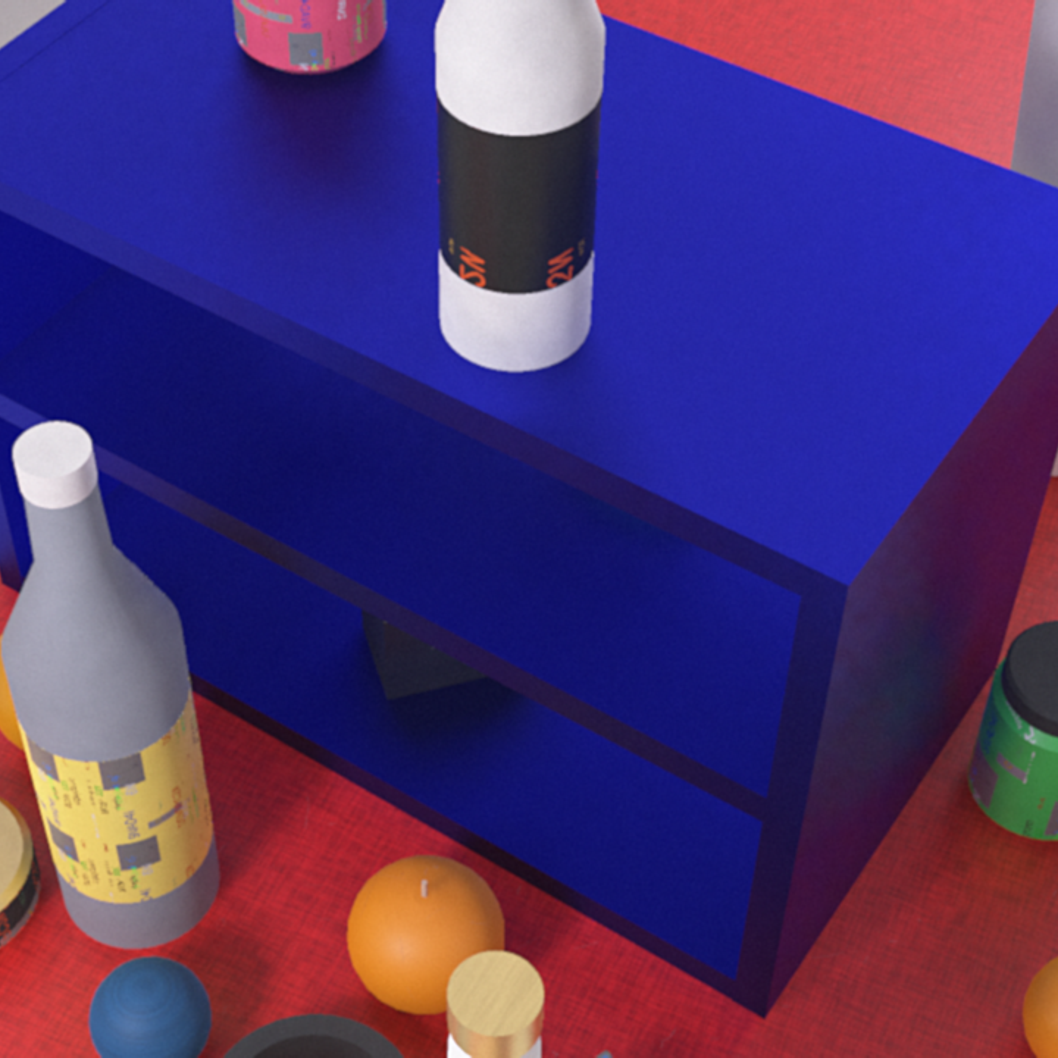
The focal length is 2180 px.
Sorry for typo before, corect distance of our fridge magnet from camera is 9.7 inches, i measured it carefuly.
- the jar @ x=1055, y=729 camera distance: 39.7 inches
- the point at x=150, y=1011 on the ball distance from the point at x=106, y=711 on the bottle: 5.8 inches
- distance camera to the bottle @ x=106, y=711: 35.5 inches
